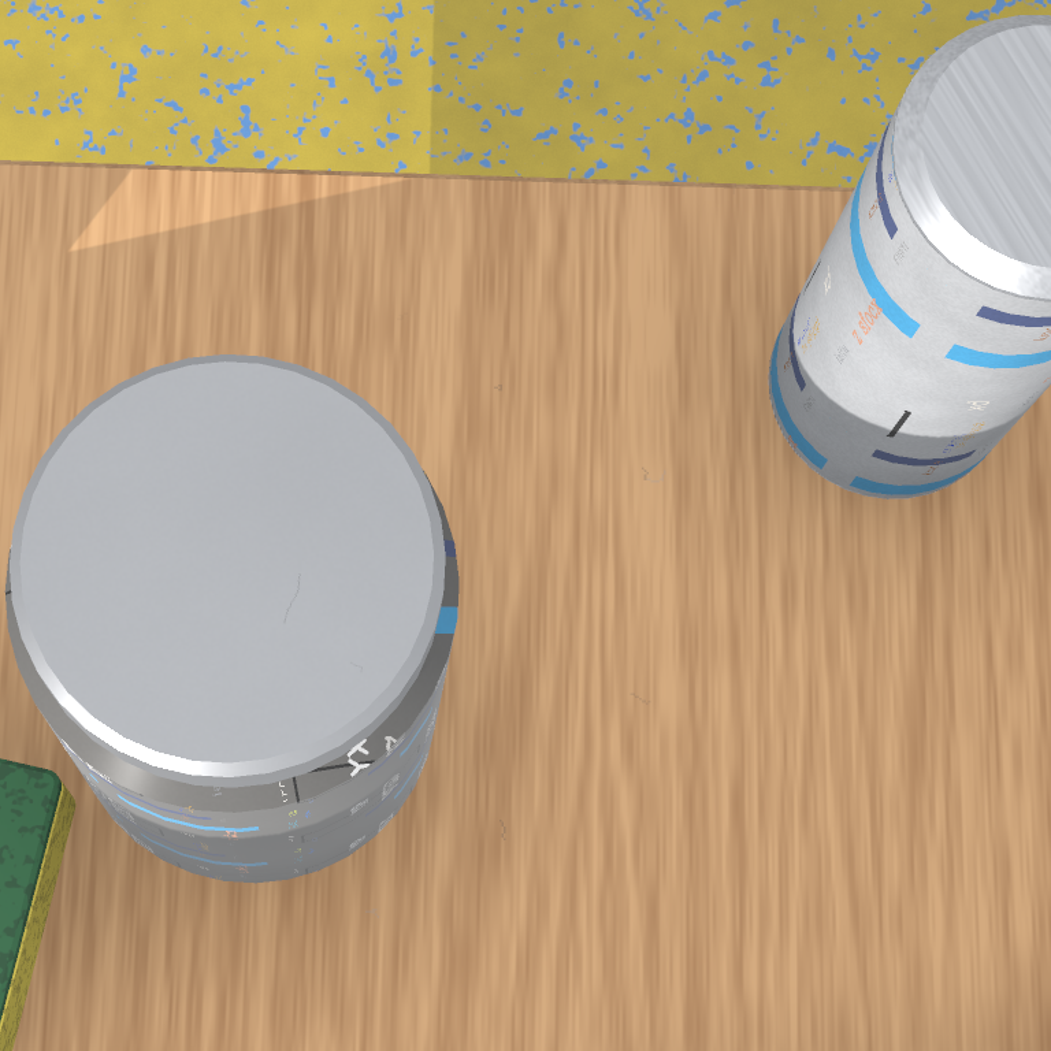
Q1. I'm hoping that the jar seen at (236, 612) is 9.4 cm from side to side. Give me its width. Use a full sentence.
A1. In reality, the jar seen at (236, 612) is 7.6 cm wide.

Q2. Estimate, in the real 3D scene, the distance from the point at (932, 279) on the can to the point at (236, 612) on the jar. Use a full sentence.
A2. Measured in 3D, the distance from the point at (932, 279) on the can to the point at (236, 612) on the jar is 13.5 cm.

